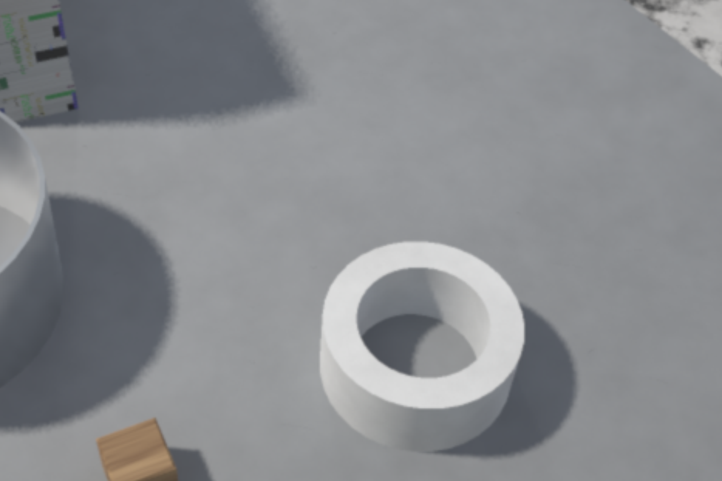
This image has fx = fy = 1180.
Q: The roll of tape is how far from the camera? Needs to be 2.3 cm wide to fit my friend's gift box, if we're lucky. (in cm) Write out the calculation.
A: Actual size ~ 11.0 cm
Endpoints: (322, 340), (520, 352)
Apparent size = sqrt((520 - 322)**2 + (352 - 340)**2) = 198 px
Distance from the camera = focal length * actual size / apparent size = 1180 * 11.0 / 198 = 65.6 cm
